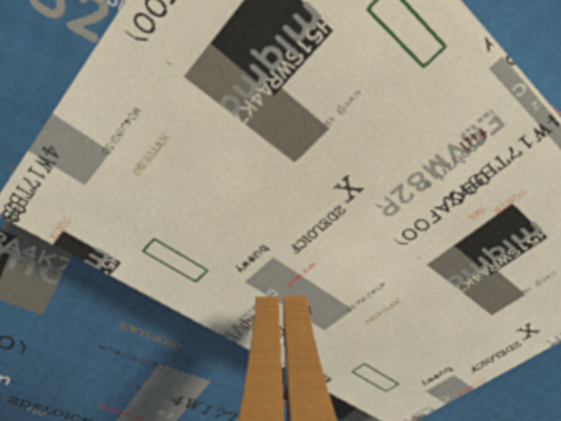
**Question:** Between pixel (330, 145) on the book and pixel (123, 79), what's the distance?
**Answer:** 5.2 centimeters

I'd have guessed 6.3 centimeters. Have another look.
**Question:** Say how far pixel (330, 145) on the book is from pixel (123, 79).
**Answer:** 5.2 centimeters

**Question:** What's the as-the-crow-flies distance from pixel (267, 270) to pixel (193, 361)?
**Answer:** 7.4 centimeters

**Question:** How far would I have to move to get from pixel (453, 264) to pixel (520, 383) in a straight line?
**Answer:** 10.2 centimeters

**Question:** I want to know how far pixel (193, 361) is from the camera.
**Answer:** 18.9 centimeters

